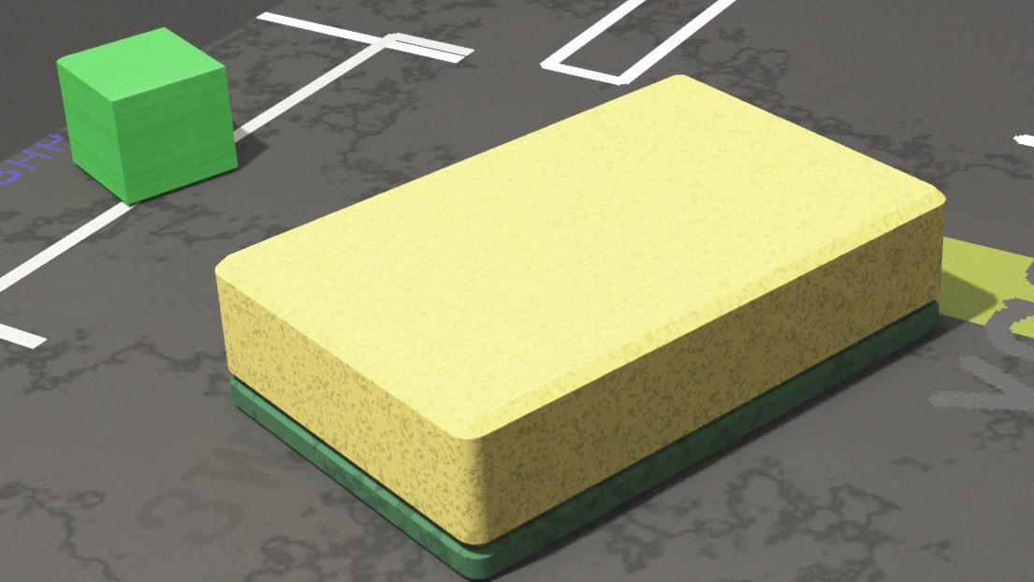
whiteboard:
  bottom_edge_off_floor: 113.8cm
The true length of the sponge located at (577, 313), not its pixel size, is 12.6cm.
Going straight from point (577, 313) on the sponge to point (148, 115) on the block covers 13.8cm.
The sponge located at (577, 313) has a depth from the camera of 34.8cm.
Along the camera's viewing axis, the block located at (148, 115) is 44.1cm out.
